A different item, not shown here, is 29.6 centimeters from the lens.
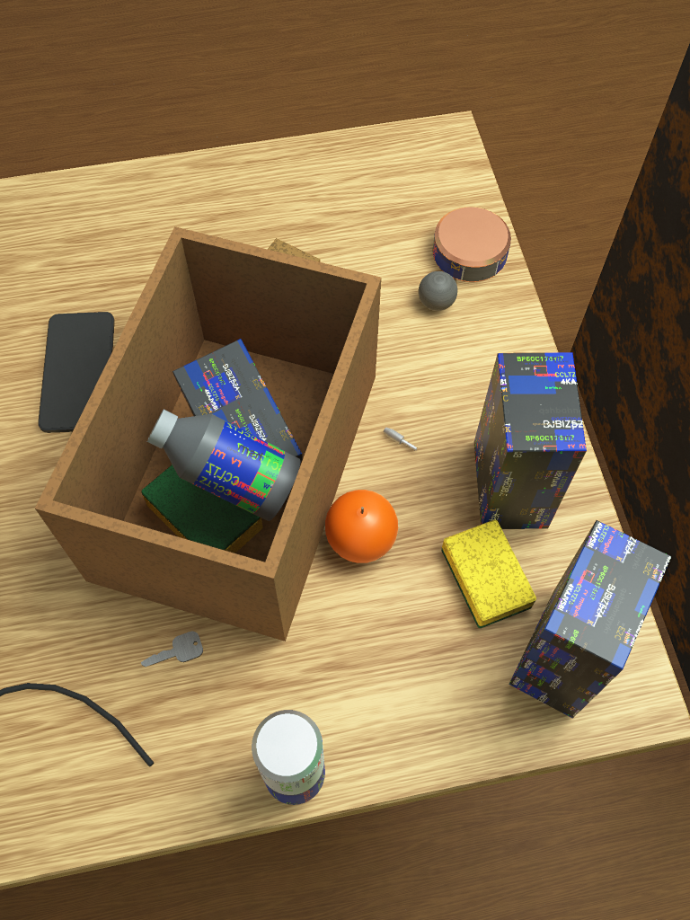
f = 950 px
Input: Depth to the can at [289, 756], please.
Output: Around 70.1 centimeters
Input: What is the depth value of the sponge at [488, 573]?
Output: Around 88 centimeters
